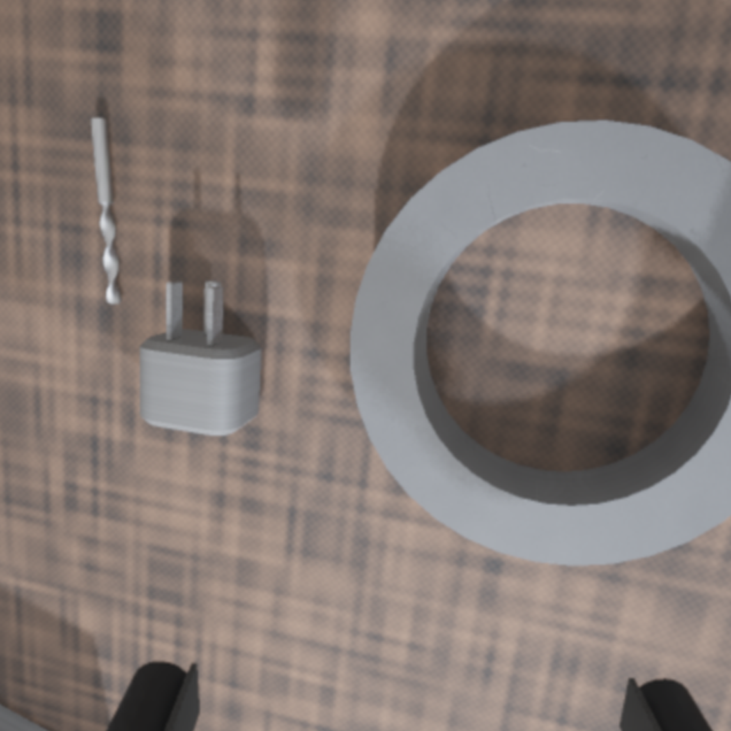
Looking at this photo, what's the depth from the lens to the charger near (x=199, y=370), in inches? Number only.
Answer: 7
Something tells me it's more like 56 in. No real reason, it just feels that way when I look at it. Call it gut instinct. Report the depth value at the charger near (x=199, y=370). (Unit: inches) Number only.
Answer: 7
